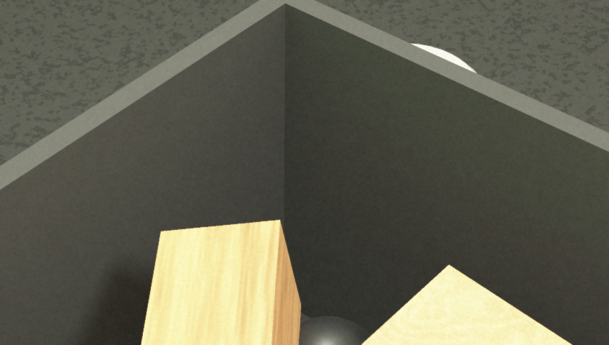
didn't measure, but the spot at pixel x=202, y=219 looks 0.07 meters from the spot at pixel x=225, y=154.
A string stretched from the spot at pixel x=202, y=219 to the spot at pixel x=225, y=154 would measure 0.03 meters.
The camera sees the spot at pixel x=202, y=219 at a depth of 0.47 meters.
